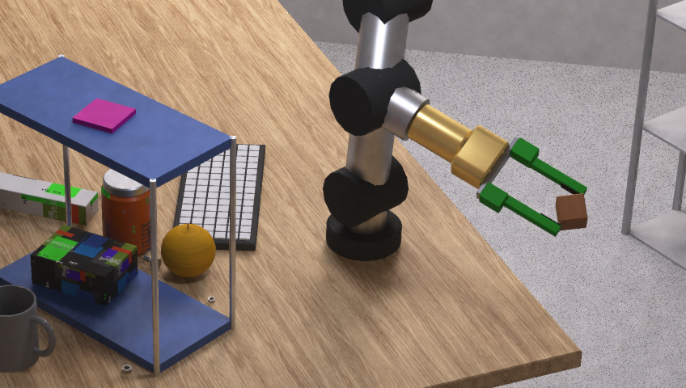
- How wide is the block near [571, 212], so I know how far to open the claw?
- I'd estimate 0.04 m.
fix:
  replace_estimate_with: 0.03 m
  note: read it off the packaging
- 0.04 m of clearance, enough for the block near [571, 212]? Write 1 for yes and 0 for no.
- 1
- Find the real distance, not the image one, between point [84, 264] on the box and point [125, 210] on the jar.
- 0.1 m
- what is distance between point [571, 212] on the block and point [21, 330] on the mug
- Straight line: 0.58 m.
